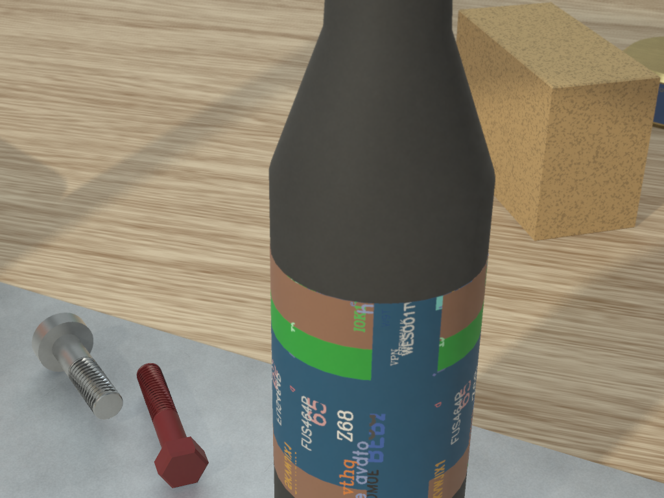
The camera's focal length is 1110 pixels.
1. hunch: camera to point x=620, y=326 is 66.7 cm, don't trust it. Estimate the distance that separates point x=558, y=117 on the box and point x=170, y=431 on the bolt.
Approximately 24.8 cm
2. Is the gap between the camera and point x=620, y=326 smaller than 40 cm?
No
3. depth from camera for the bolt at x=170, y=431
Approximately 39.5 cm
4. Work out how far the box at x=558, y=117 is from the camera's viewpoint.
Approximately 52.8 cm
